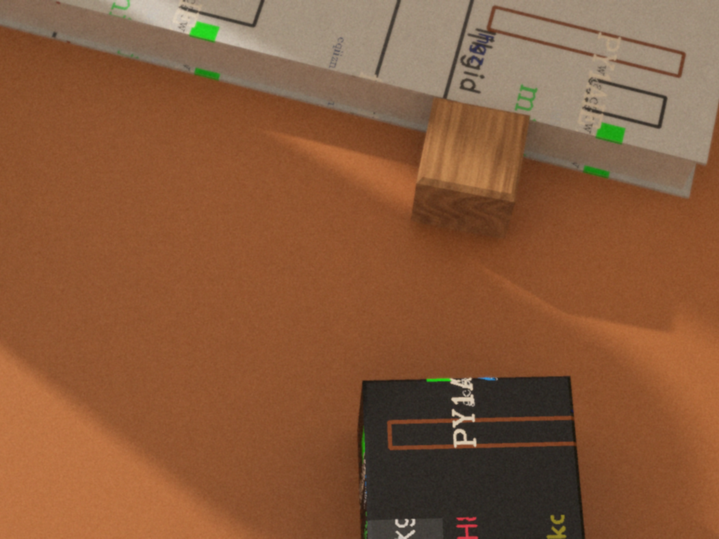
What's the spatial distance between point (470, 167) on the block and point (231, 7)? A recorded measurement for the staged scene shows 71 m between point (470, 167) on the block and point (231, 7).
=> That 71 m doesn't fit this picture. I'd estimate 71 mm.
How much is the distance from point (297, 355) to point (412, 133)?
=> 64 mm
